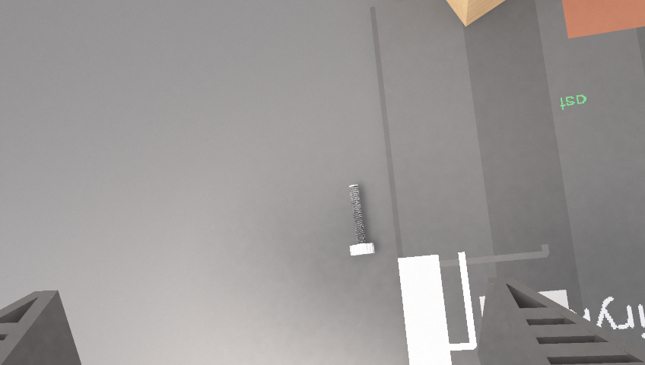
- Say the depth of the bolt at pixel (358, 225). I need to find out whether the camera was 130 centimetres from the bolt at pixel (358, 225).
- 17.2 centimetres
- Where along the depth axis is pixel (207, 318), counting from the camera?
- 18.3 centimetres
